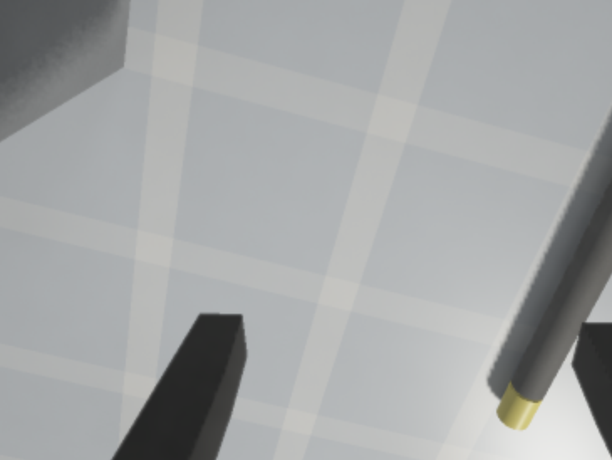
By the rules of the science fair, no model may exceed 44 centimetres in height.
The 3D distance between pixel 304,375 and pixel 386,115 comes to 9 centimetres.
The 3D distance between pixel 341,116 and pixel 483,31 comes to 4 centimetres.
